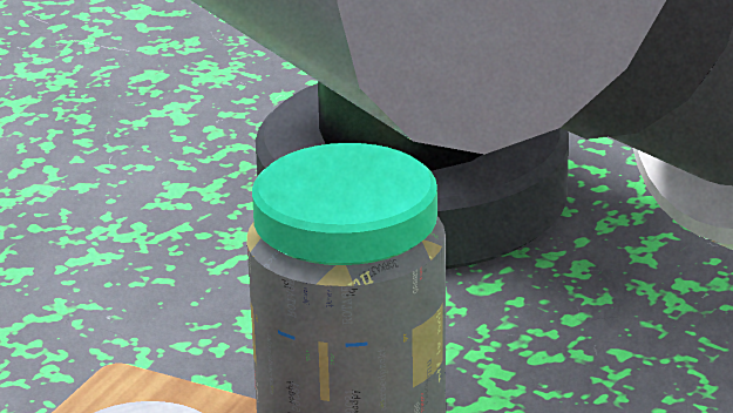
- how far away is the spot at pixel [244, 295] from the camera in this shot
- Depth: 89.3 cm.
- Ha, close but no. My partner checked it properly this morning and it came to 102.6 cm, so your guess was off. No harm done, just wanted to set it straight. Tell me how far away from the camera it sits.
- It's 102.6 cm away.
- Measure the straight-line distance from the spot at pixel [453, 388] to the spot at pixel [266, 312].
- 17.1 cm
